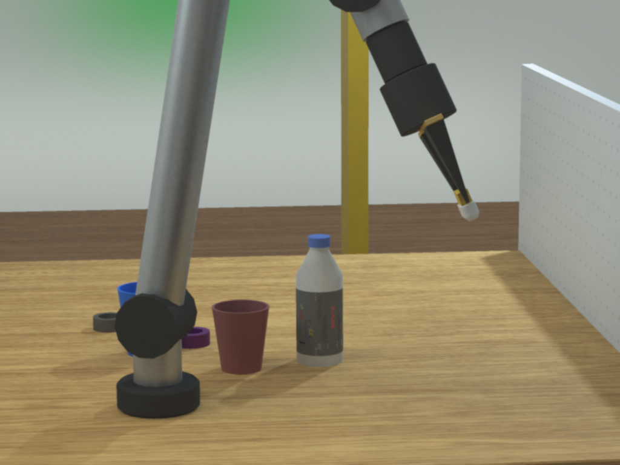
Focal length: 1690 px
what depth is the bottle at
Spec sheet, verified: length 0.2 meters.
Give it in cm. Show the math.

Physical size = 20.0 cm, as given
Endpoints: (319, 234), (319, 366)
Size in the image = 366 − 234 = 132 px
Distance from the camera = focal length × physical size ÷ size in the image = 1690 × 20.0 ÷ 132 = 256.1 cm
